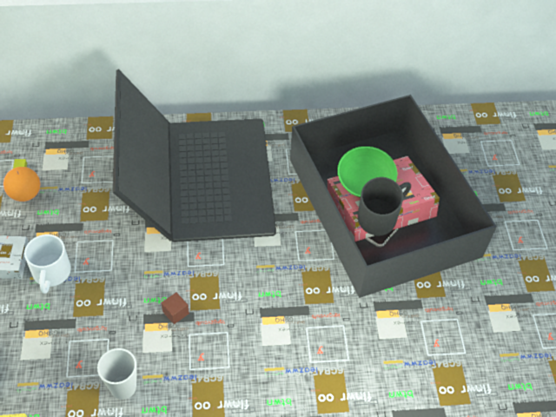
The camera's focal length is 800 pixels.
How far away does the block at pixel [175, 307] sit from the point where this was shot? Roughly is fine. 1.6m
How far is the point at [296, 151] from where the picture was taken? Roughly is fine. 1.8m
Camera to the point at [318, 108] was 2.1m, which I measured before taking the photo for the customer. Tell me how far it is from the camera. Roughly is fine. 2.1m
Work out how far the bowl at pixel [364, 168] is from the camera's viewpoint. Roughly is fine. 1.8m
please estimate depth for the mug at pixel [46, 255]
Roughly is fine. 1.7m
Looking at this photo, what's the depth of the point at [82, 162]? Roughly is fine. 1.9m
